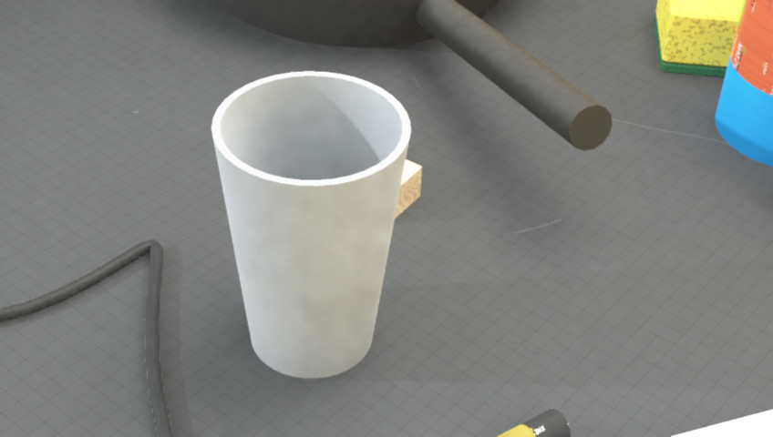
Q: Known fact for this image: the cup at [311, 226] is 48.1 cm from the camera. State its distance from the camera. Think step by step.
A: Distance = 48.1 cm (given)
No estimate is needed, so the answer is 48.1 cm.
